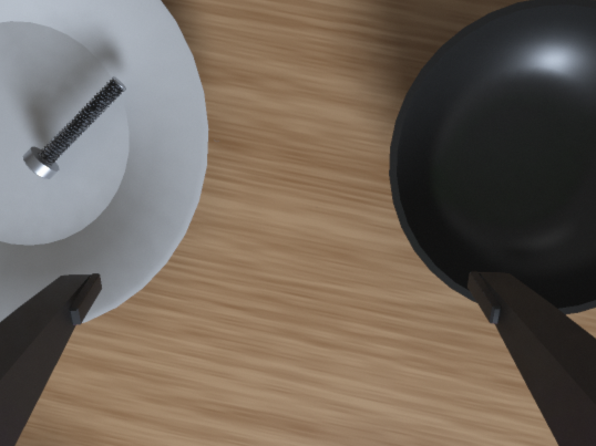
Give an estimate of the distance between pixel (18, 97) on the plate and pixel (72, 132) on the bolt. 3.7 cm
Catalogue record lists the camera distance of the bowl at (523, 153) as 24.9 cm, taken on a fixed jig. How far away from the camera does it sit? 24.9 cm, as you mentioned.
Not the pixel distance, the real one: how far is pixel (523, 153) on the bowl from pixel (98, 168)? It comes to 19.4 cm.
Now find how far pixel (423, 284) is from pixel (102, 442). It comes to 18 cm.
